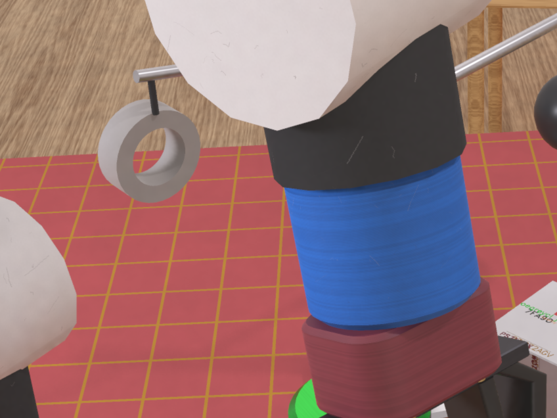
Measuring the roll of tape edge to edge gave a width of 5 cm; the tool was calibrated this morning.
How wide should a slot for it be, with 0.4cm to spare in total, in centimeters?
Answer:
That comes to 5.4cm.
